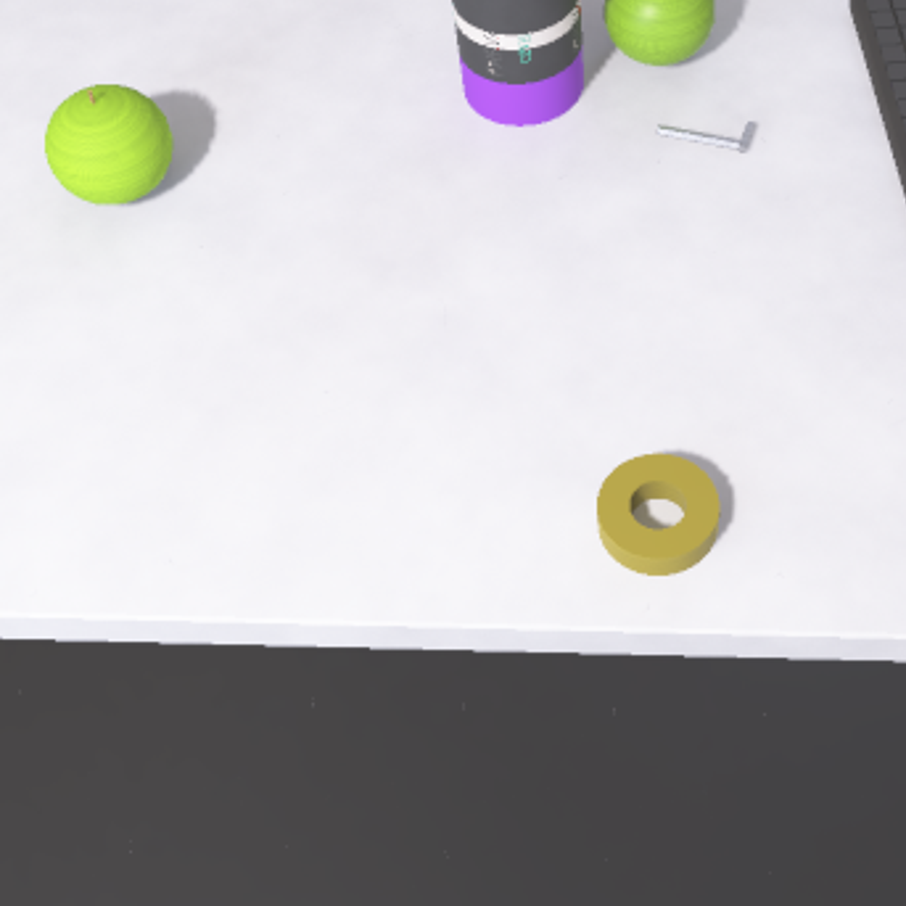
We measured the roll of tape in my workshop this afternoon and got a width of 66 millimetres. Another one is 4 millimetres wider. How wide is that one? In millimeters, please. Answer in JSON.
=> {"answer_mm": 70}
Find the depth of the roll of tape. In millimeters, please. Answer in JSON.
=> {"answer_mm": 844}
